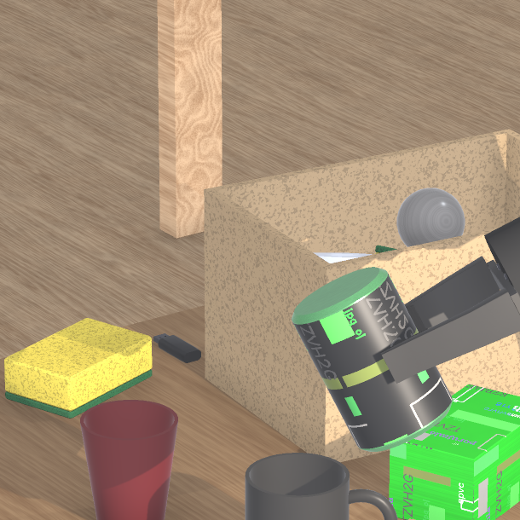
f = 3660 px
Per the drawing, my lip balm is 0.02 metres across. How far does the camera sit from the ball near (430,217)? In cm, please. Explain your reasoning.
Real size: about 5.3 cm
Endpoints: (397, 221), (461, 208)
Size in the image = sqrt((461 - 397)^2 + (221 - 208)^2) = 65 px
Depth = focal length * real size / size in the image = 3660 * 5.3 / 65 = 298.4 cm
